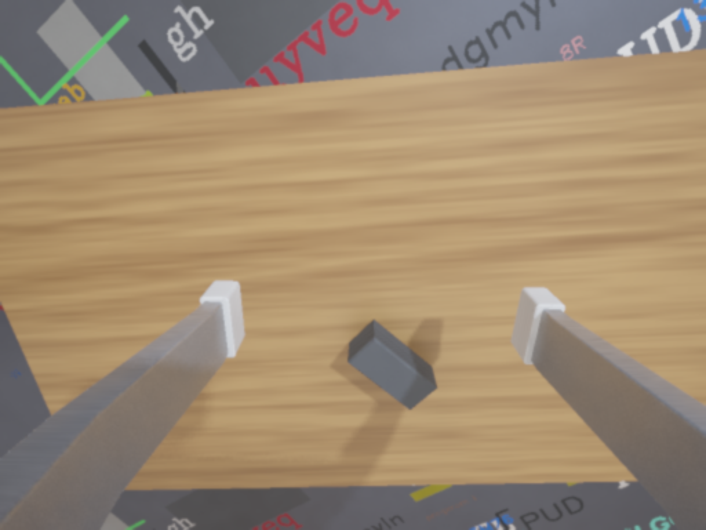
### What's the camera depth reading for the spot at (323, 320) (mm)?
Measured from the camera, the spot at (323, 320) is 216 mm away.

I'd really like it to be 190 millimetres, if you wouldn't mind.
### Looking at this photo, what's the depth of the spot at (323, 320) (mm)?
The distance between the lens and the spot at (323, 320) is 216 mm.

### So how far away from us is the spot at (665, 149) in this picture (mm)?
The scene depth at the spot at (665, 149) is 176 mm.

